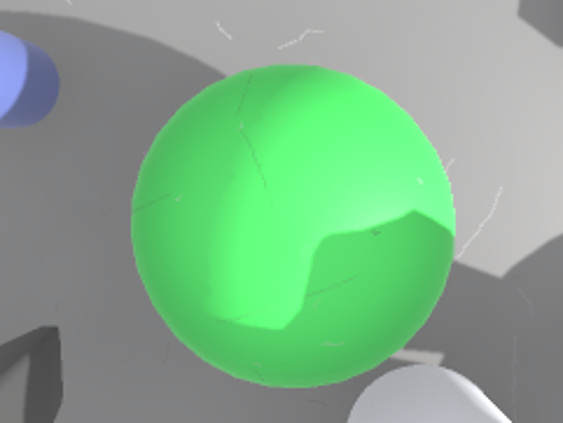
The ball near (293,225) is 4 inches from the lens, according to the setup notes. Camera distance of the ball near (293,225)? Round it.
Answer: The camera is 4 inches from the ball near (293,225).
